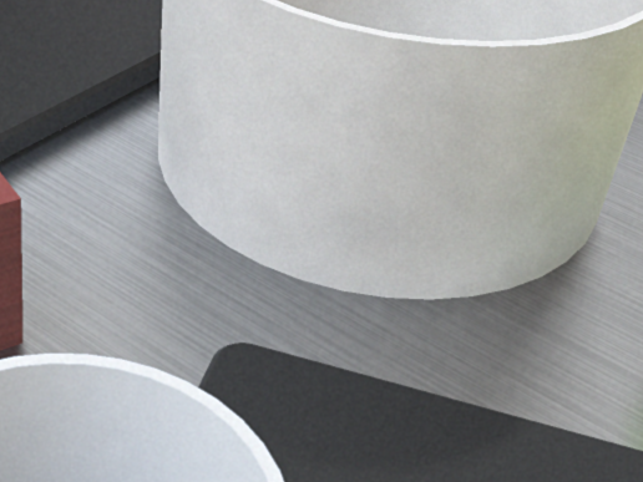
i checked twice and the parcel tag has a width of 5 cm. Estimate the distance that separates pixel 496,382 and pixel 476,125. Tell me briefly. Around 7.9 cm.
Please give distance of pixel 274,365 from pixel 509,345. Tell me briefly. Looks like 8 cm.
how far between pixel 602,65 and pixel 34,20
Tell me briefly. The distance is about 24.1 cm.
